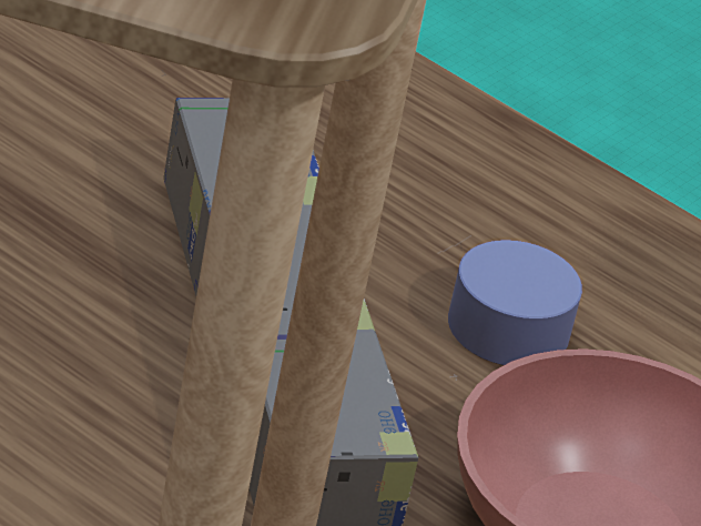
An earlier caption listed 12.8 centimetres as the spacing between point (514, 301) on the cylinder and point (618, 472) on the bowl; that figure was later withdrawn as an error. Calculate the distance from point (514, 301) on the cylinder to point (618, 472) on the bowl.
7.4 centimetres

